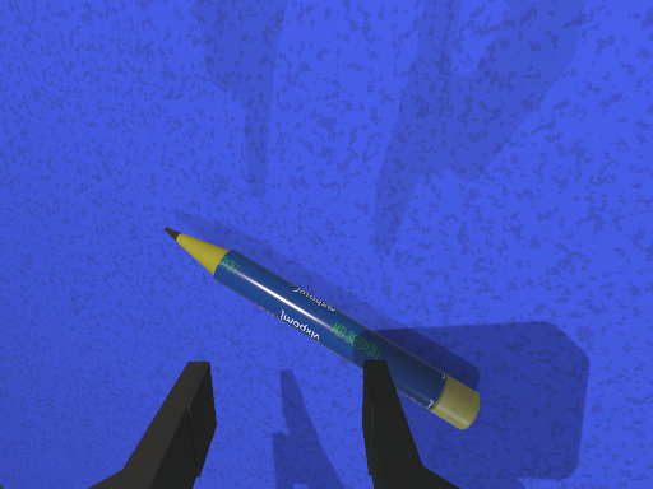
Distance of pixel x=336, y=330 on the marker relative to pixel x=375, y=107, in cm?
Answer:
8.4
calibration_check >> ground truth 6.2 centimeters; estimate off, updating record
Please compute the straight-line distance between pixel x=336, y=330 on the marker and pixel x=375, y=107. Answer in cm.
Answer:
6.2
